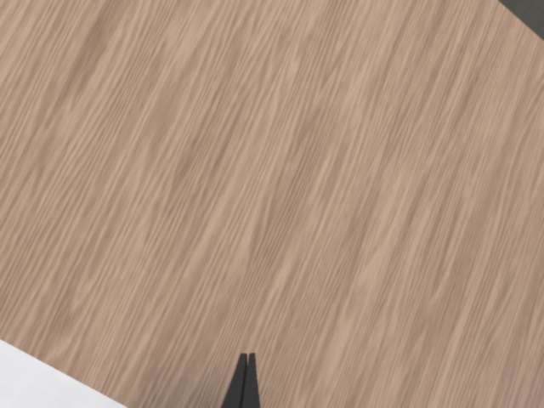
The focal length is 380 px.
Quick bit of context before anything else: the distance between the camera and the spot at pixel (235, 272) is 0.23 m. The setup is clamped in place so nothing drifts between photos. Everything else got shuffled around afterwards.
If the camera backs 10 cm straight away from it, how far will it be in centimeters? 33
